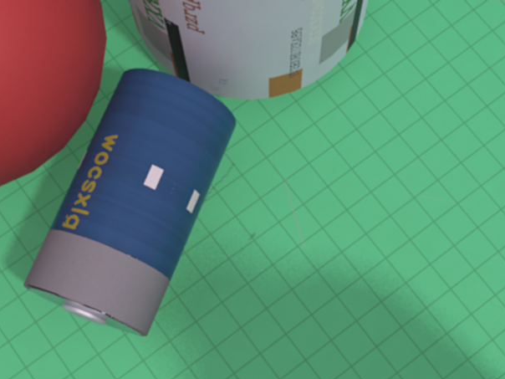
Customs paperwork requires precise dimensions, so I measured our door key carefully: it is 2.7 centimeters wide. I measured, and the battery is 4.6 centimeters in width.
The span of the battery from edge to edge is 4.6 centimeters.
